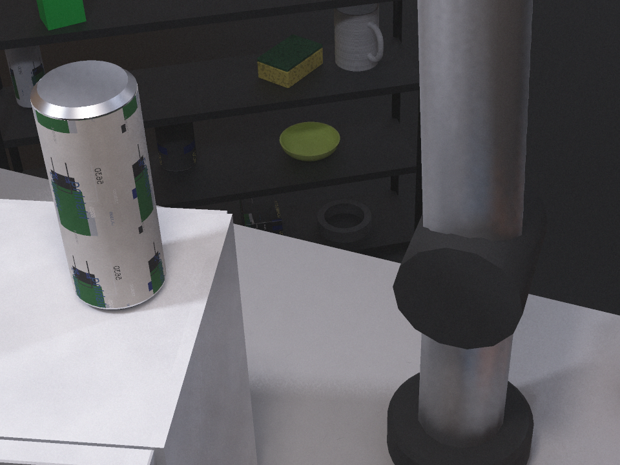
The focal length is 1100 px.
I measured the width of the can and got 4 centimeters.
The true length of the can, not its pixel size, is 11 centimeters.
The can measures 4 centimeters across.
